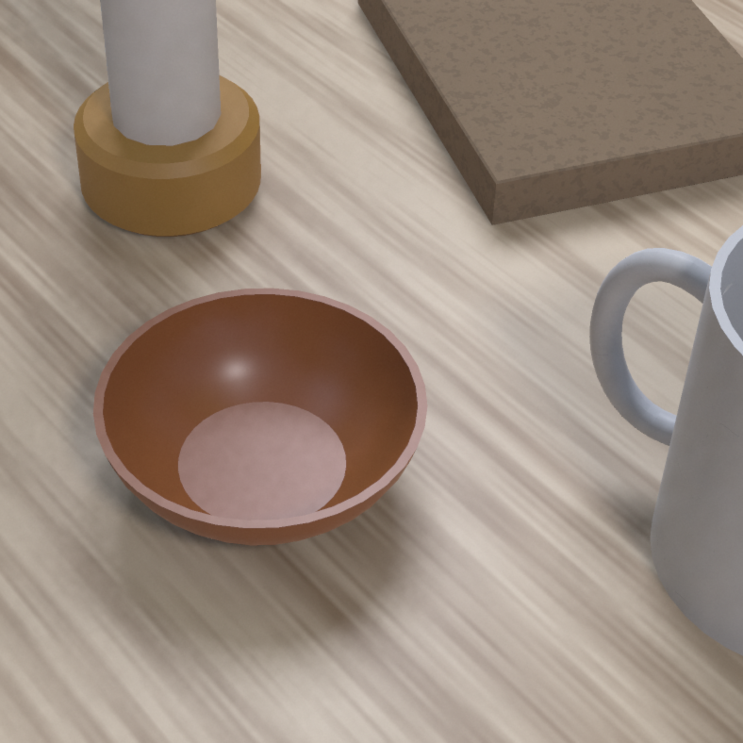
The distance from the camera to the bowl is 544 mm.
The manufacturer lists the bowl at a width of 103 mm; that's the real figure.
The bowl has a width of 103 mm.
